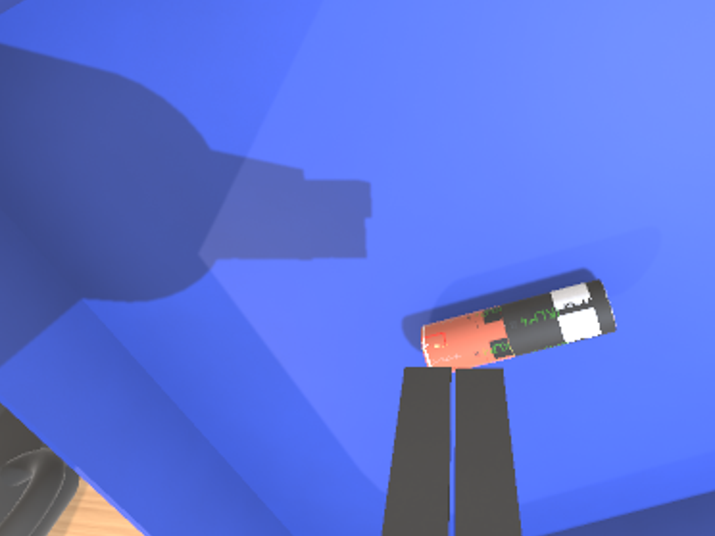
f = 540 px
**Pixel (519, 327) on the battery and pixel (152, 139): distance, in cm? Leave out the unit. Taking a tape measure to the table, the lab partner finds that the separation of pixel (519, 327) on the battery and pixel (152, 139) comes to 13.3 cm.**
13.3

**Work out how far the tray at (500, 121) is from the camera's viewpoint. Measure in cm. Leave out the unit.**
15.8

